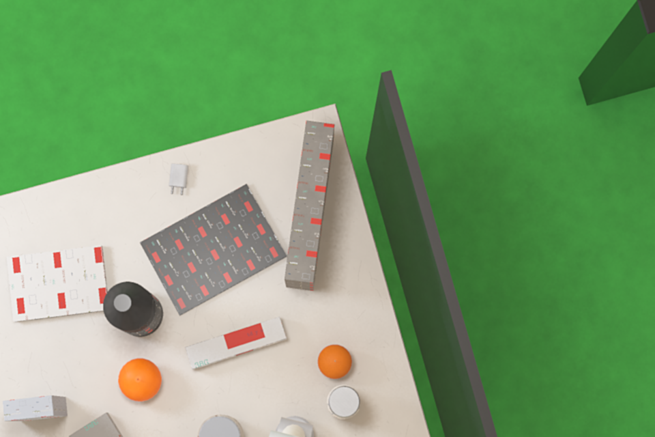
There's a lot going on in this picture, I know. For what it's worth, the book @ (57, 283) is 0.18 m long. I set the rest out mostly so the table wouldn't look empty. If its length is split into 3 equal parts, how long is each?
0.06 m
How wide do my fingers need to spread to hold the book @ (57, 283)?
Around 0.12 m
